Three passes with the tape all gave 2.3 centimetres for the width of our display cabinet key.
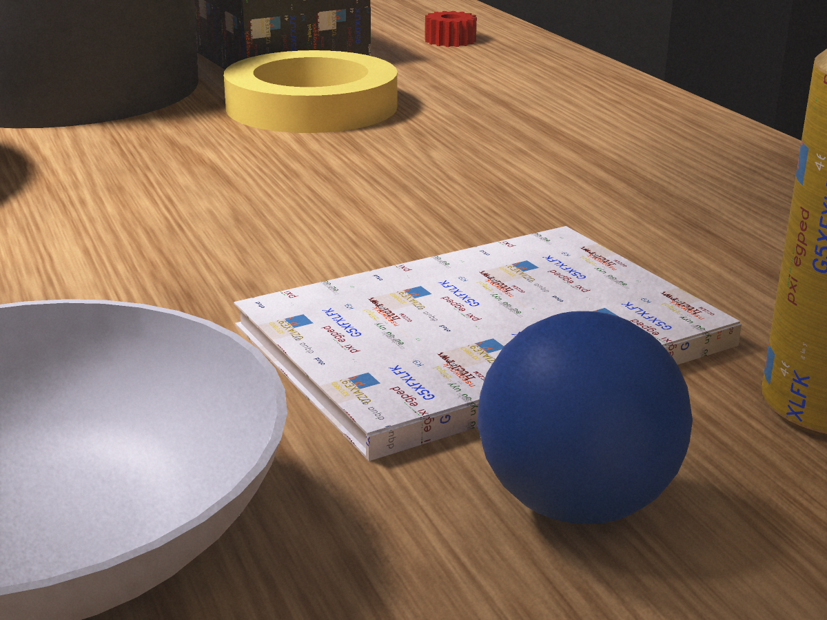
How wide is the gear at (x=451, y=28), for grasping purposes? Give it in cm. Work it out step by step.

Distance ~ 94.4 cm
Endpoints: (425, 28), (475, 28)
Apparent span = 475 - 425 = 50 px
Focal length ~ 1180 px
True span = distance * apparent span / focal length = 94.4 * 50 / 1180 = 4.0 cm
